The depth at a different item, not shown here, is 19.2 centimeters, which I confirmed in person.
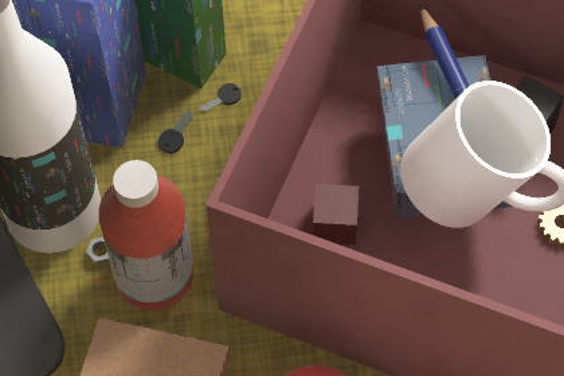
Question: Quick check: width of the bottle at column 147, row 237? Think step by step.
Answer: Depth: about 95.0 cm
Edge pixels: (105, 241), (187, 228)
Size in pixels = sqrt((187 - 105)^2 + (241 - 228)^2) = 83 px
Focal length: about 1340 px
Physical size = depth * size in pixels / focal length = 95.0 * 83 / 1340 = 5.9 cm
